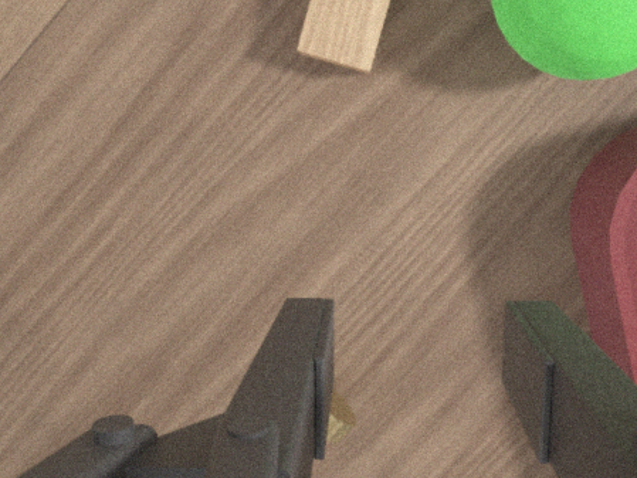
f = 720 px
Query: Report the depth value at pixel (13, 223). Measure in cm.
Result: Relative to the camera, pixel (13, 223) sits at a depth of 31.3 cm.
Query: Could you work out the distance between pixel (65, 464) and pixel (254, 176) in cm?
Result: A straight line from pixel (65, 464) to pixel (254, 176) would be 23.4 cm long.
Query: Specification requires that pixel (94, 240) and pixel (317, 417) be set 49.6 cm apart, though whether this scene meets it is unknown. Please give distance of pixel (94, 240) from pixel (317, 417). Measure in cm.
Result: A string stretched from pixel (94, 240) to pixel (317, 417) would measure 22.4 cm.
